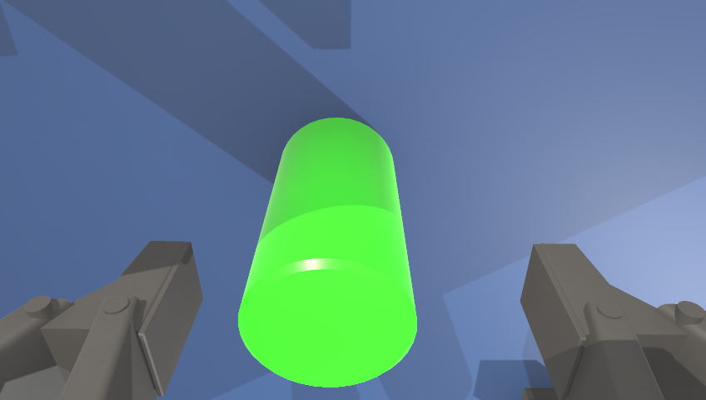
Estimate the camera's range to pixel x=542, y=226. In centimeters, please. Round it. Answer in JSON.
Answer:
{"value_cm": 17}
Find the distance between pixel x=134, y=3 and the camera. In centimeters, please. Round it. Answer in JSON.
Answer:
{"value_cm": 13}
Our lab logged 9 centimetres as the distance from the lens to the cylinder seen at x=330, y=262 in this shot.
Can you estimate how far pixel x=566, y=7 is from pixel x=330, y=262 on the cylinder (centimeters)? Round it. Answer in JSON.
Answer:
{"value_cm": 10}
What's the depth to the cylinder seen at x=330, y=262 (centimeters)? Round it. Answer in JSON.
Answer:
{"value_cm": 9}
